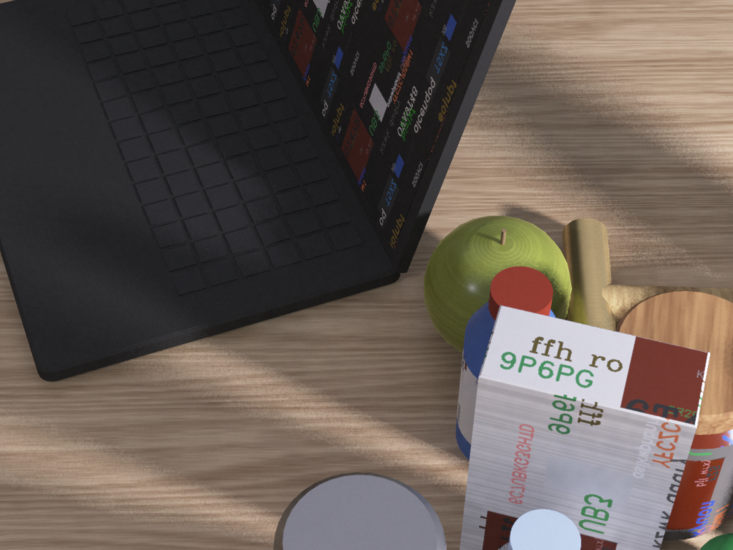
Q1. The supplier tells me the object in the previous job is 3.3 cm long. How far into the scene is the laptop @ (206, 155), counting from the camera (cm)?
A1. 93.9

